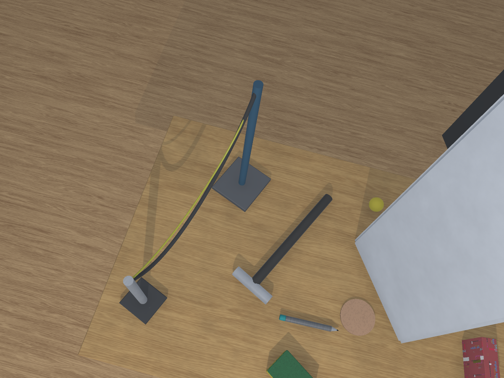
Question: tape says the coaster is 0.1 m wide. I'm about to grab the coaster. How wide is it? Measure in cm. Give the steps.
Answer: Physical span = 10.0 cm (given)
There's nothing to calculate: the width is 10.0 cm.
